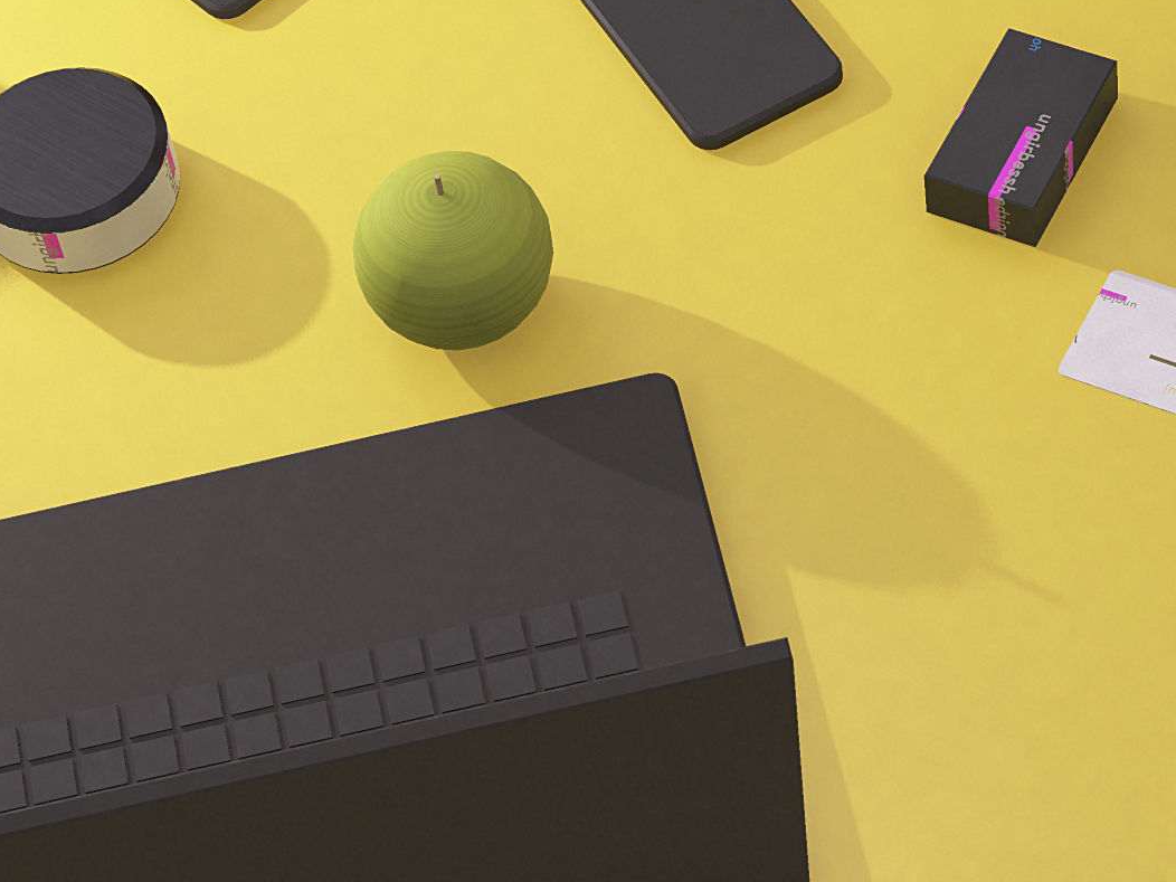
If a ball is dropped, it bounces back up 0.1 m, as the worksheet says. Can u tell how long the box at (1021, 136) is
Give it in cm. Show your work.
Depth: about 164.5 cm
Endpoints: (971, 226), (1069, 47)
Size in pixels = sqrt((1069 - 971)^2 + (226 - 47)^2) = 204 px
Focal length: about 4210 px
True size = depth * size in pixels / focal length = 164.5 * 204 / 4210 = 8.0 cm
